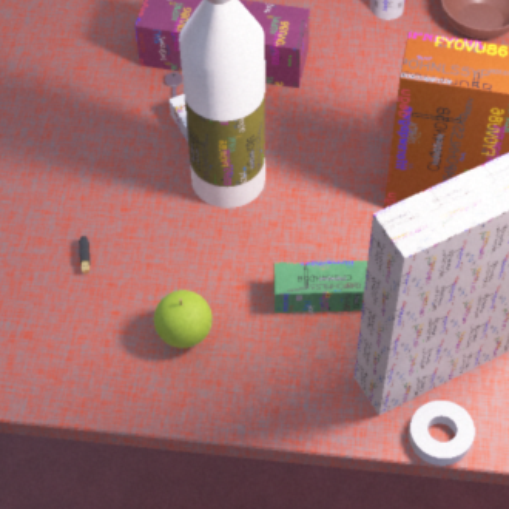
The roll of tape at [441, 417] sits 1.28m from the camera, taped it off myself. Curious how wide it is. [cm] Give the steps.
Distance ≈ 128.0 cm (given)
Endpoints: (409, 433), (472, 433)
Apparent size = 472 - 409 = 63 px
Focal length ≈ 1240 px
Actual size = distance * apparent size / focal length = 128.0 * 63 / 1240 = 6.5 cm
